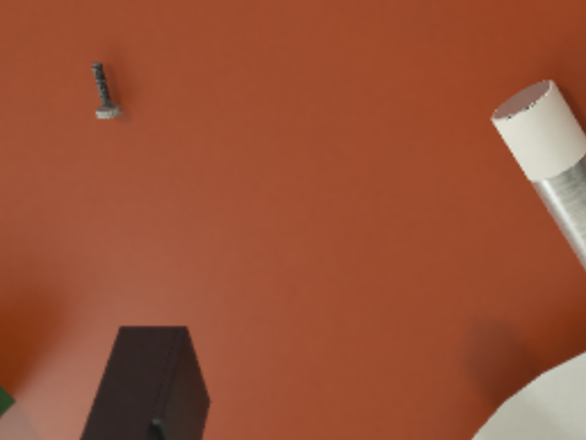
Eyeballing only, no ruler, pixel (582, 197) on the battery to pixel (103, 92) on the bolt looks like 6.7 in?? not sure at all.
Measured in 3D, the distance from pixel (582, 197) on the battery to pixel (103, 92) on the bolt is 5.5 in.
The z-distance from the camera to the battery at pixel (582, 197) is 7.8 in.
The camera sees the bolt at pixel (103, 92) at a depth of 9.8 in.
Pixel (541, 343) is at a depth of 9.6 in.
